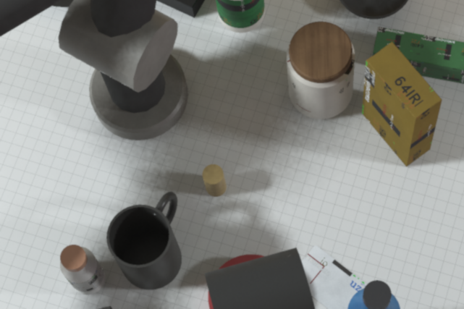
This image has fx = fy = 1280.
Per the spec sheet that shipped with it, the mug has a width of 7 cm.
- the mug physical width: 7 cm
